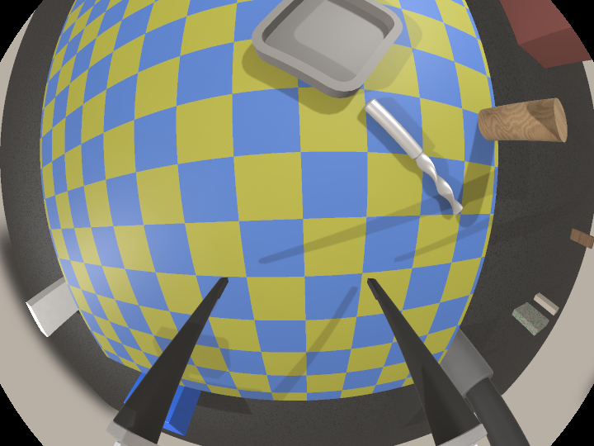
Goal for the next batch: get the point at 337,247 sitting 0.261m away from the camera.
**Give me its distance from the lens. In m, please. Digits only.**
0.153

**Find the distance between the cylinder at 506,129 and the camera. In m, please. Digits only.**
0.093

